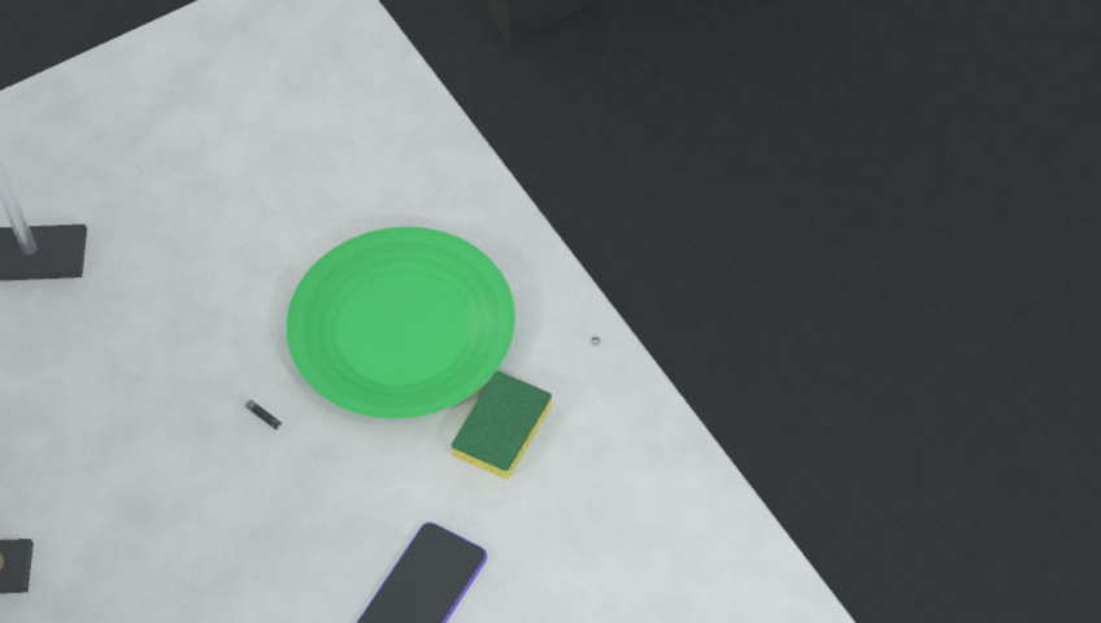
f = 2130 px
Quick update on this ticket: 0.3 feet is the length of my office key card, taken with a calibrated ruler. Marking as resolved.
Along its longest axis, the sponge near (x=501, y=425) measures 0.3 feet.
